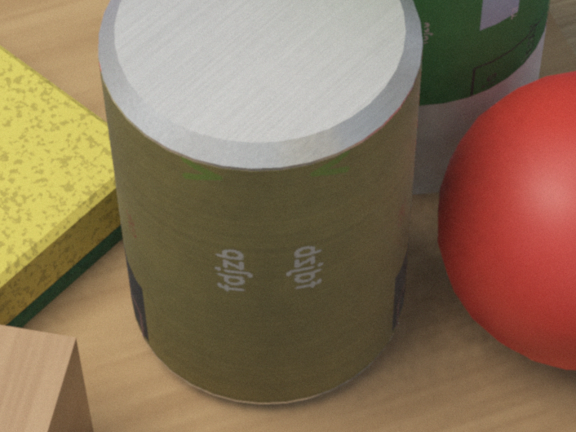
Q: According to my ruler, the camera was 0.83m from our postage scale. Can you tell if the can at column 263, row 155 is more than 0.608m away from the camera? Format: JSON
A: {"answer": false}
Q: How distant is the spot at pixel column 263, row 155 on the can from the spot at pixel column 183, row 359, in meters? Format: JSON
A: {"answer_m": 0.095}
